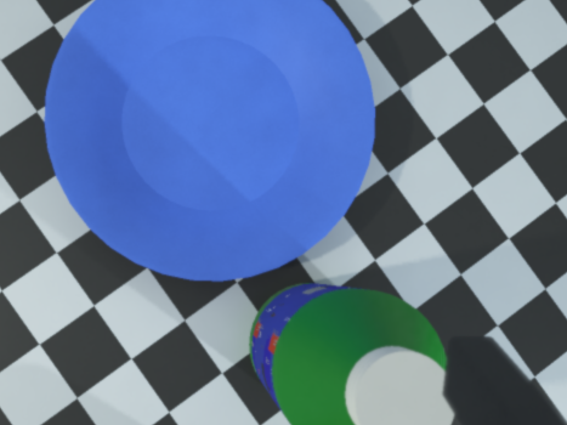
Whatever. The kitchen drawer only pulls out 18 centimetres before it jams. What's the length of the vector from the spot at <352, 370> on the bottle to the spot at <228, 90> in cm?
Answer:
19.2
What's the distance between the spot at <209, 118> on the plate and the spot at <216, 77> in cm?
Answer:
2.2
